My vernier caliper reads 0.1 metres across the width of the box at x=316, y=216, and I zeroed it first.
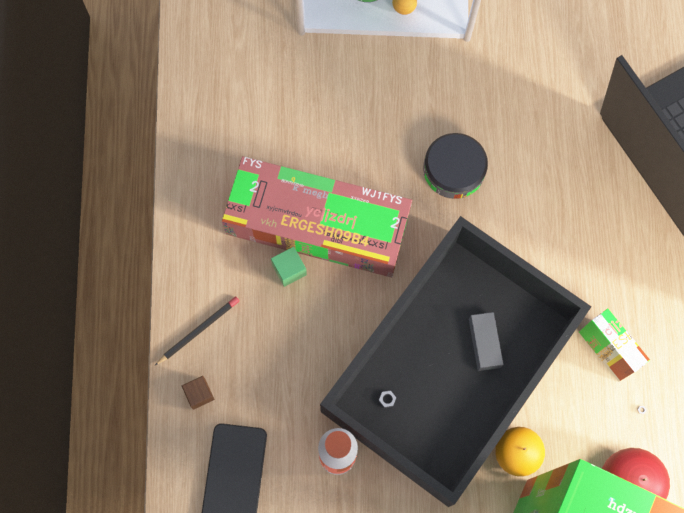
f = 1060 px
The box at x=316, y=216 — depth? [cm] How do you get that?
Real span: about 10.0 cm (as stated)
Opposite edges: (305, 254), (325, 177)
Span in pixels = sqrt((325 - 305)^2 + (254 - 177)^2) = 80 px
Distance = focal length * real span / span in pixels = 1060 * 10.0 / 80 = 132.5 cm
